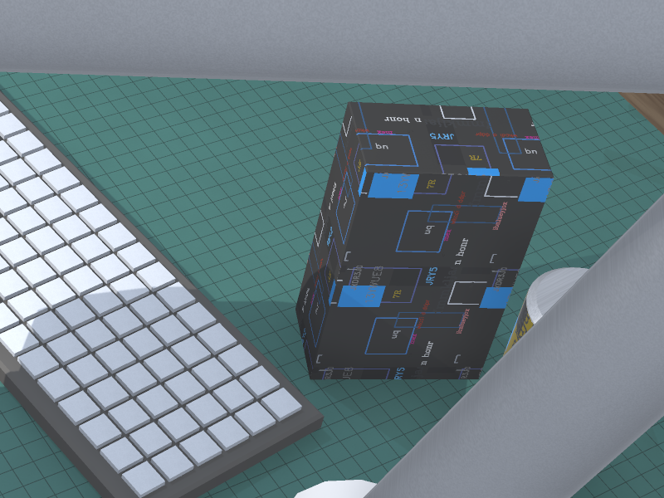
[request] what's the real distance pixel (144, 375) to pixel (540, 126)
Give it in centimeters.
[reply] 38.7 centimeters
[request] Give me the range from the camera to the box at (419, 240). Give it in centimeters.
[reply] 91.4 centimeters
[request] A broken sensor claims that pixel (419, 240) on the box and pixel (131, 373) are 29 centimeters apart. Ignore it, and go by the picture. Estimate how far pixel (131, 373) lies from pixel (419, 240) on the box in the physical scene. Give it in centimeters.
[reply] 17.4 centimeters
